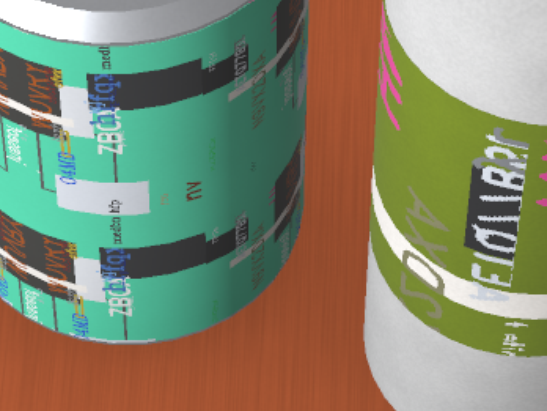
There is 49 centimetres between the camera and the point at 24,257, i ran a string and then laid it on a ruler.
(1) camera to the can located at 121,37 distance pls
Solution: 43.5 centimetres.
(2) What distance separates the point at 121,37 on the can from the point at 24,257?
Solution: 6.7 centimetres
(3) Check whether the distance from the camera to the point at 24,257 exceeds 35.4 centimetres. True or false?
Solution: True
